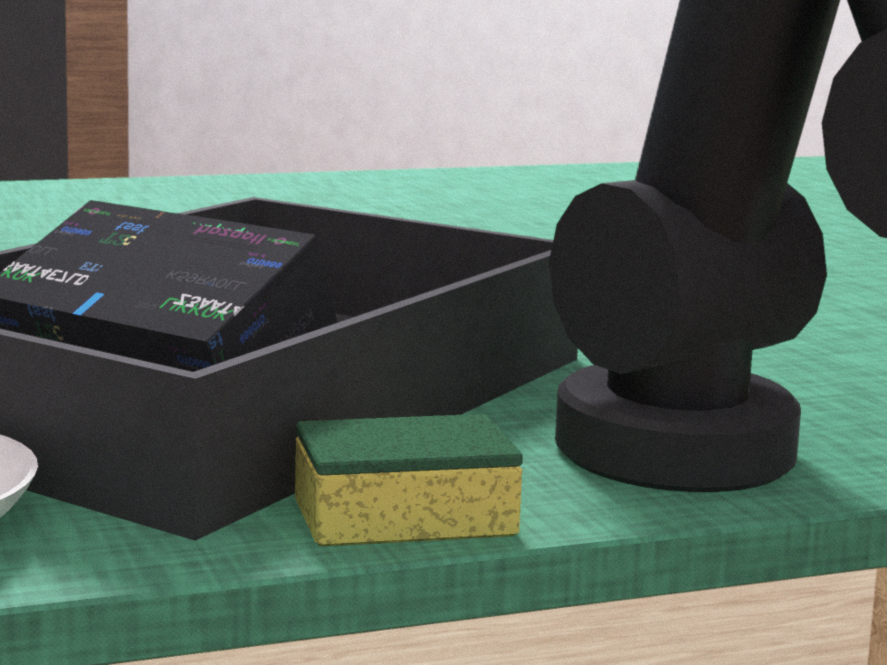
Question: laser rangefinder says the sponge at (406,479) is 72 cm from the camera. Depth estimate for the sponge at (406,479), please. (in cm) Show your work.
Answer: Depth = 72.0 cm (given)
There's nothing to calculate: the depth is 72.0 cm.
